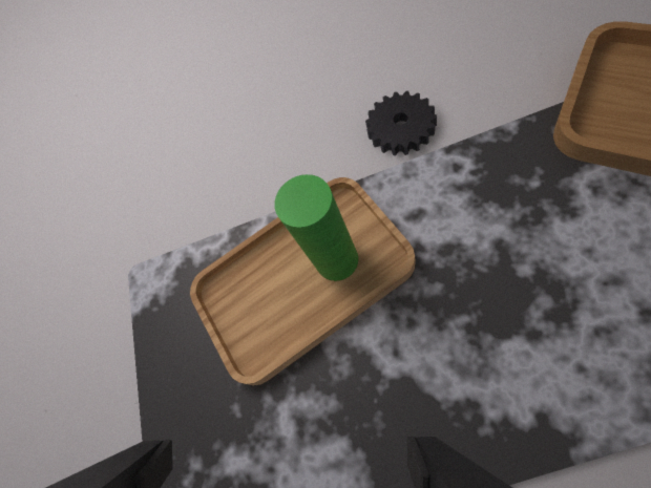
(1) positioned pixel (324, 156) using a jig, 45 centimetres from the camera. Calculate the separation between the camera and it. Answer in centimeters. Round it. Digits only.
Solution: 45
